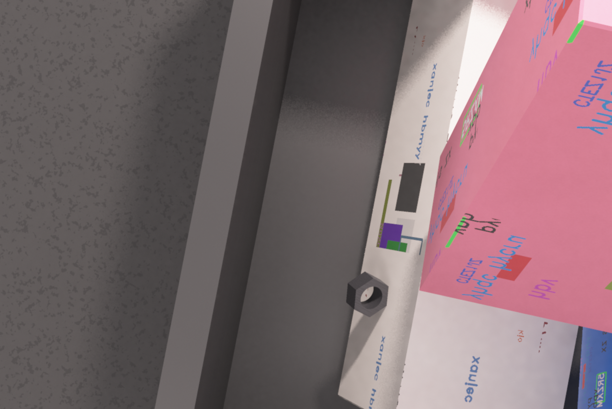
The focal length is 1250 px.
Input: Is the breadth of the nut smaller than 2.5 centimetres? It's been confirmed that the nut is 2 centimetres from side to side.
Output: Yes
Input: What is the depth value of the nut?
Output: 55.2 centimetres
